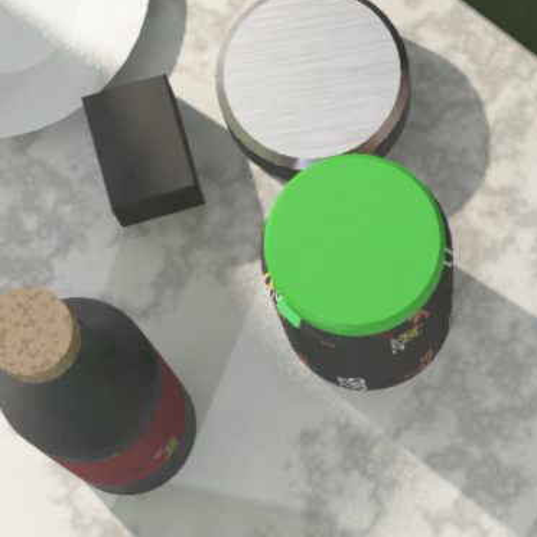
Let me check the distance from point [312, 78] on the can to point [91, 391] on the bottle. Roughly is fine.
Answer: 0.22m
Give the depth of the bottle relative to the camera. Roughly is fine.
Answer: 0.78m
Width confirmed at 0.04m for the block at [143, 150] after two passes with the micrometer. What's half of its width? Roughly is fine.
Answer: 0.02m
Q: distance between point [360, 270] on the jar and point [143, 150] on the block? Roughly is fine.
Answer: 0.17m
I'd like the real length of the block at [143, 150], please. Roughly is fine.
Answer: 0.06m
